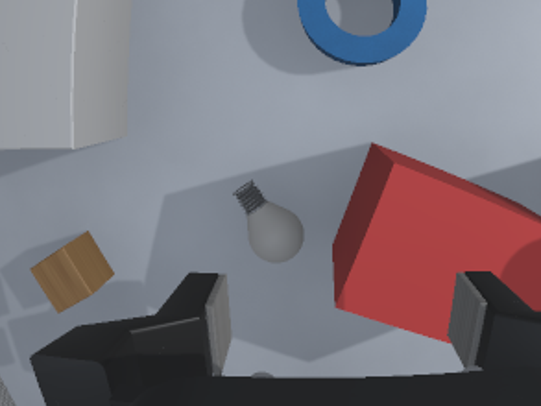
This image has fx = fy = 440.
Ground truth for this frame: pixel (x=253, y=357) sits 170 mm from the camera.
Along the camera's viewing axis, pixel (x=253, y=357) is 170 mm out.
